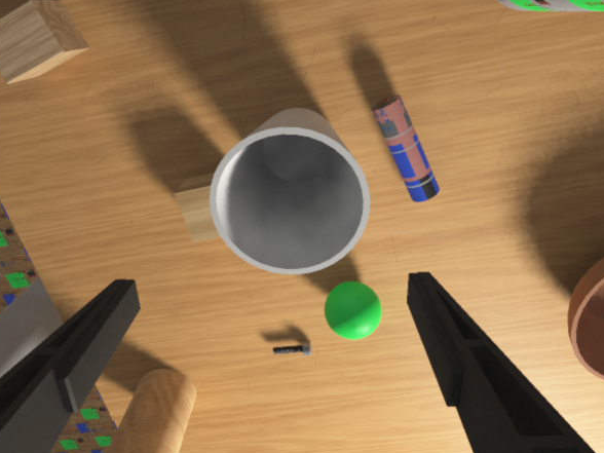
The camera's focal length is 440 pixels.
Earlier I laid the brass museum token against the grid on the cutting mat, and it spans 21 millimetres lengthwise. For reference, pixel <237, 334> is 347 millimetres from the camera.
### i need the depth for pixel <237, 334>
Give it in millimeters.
No need to estimate: it's 347 millimeters.

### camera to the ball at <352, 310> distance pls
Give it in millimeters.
The camera is 289 millimeters from the ball at <352, 310>.

